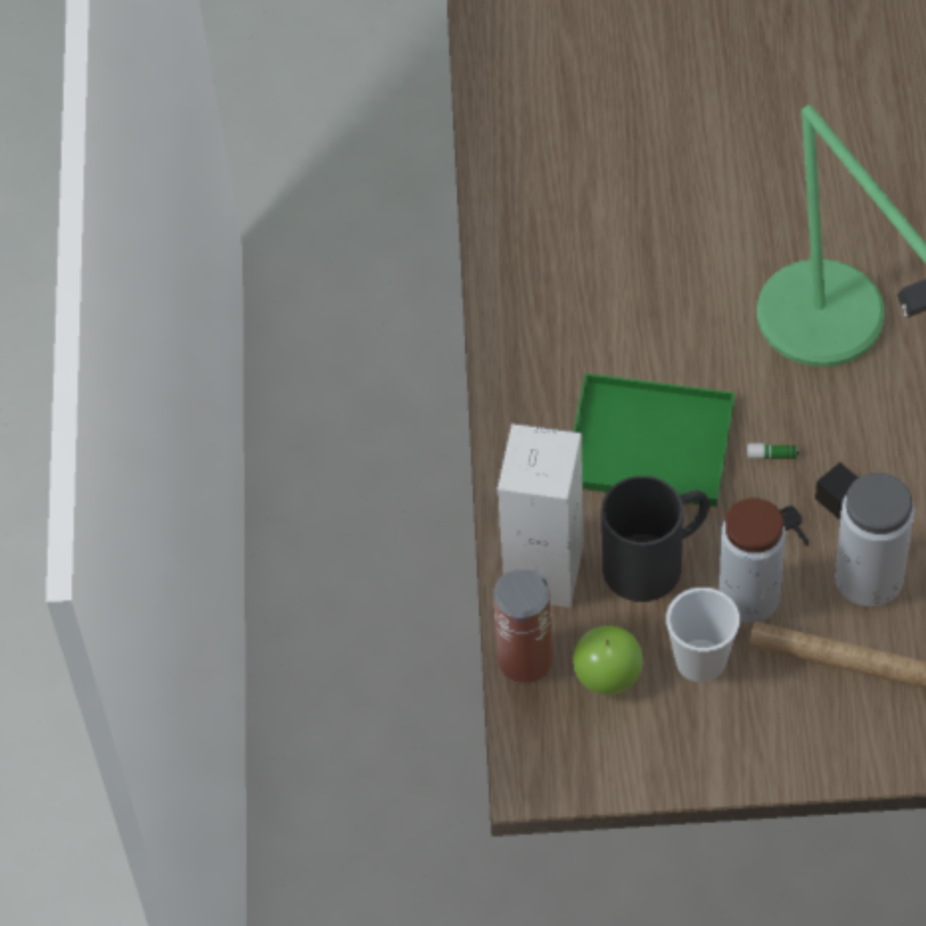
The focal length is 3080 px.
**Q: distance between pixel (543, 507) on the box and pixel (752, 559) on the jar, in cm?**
~20 cm

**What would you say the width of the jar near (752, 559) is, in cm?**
~6 cm

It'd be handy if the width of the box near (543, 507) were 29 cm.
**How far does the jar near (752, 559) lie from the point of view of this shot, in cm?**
~291 cm

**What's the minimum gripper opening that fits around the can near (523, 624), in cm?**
~5 cm

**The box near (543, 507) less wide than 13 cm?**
Yep

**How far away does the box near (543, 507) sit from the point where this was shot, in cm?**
~288 cm

